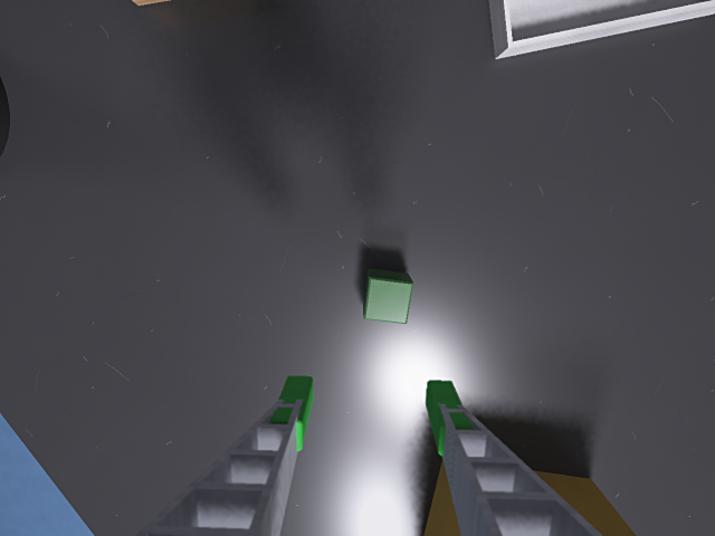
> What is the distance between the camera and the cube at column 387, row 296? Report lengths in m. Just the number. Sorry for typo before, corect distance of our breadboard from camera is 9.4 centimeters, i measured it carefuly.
0.208
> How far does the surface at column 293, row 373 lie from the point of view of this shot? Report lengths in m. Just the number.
0.243
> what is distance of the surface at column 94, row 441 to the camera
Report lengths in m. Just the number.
0.252
